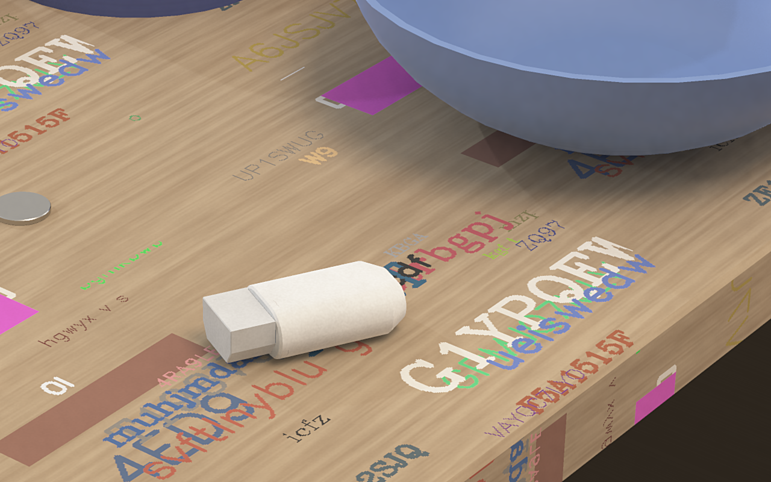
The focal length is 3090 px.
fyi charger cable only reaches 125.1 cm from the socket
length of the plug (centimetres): 5.8
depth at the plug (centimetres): 87
